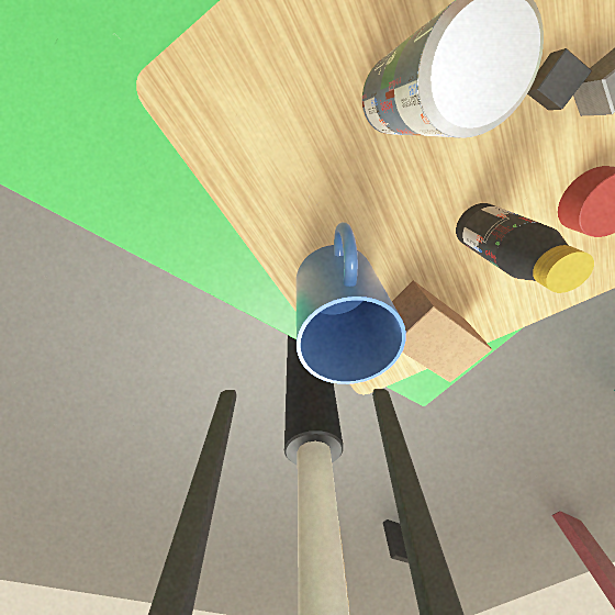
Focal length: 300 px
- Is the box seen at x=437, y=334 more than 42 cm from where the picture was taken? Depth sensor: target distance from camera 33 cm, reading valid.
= No
